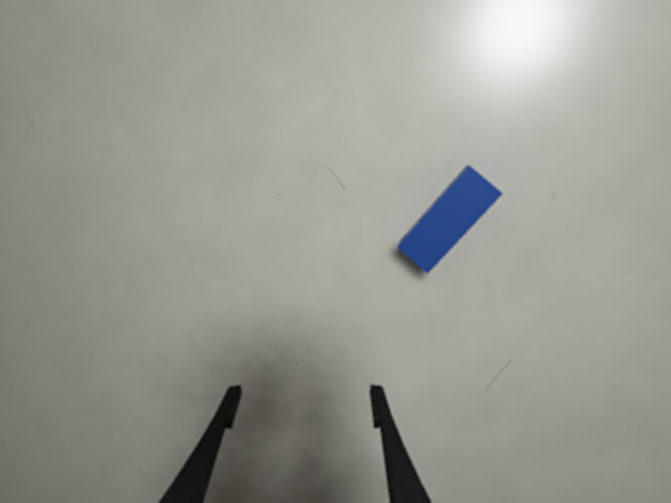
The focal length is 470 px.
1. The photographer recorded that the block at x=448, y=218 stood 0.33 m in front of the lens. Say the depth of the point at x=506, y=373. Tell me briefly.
Depth: 0.37 m.
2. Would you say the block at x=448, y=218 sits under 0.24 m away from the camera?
No
